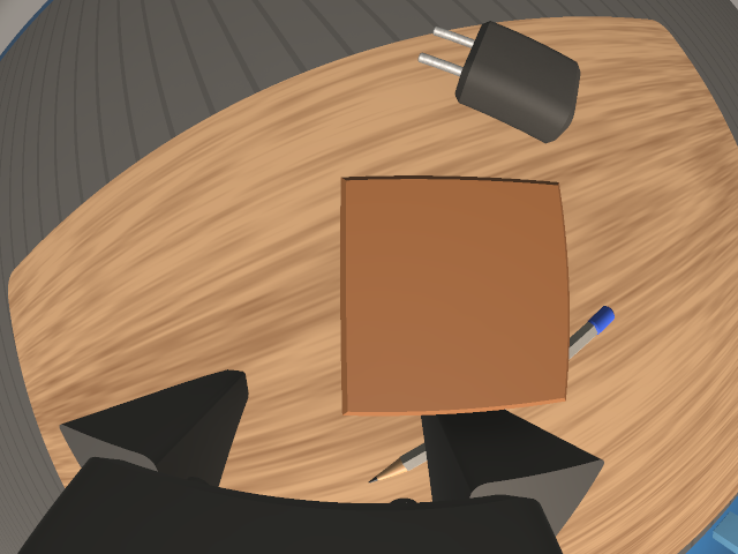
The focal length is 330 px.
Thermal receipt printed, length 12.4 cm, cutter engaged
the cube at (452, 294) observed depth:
6.6 cm
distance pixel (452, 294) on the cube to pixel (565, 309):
2.7 cm
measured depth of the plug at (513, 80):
9.6 cm
